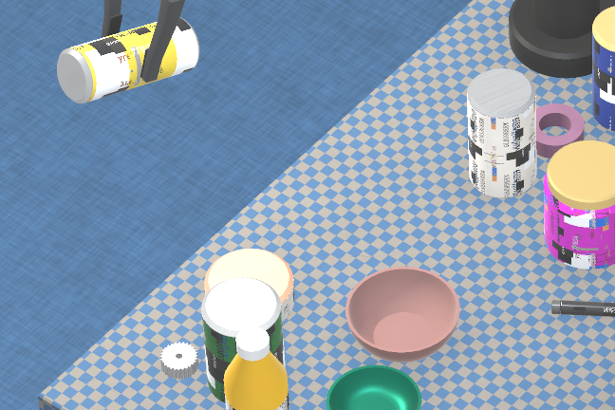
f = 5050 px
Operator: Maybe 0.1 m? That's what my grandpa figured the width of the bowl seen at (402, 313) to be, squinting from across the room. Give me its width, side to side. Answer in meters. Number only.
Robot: 0.11
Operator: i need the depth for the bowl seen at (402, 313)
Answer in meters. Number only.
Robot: 4.82
